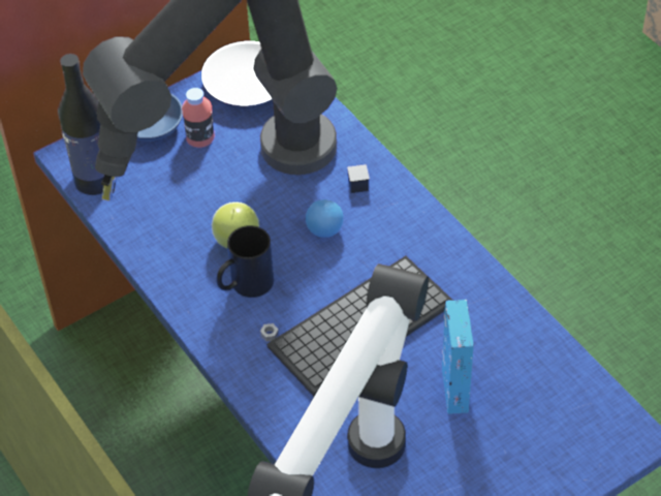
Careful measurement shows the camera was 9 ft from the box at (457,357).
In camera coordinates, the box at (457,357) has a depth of 9 ft.
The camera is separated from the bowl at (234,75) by 11 ft.
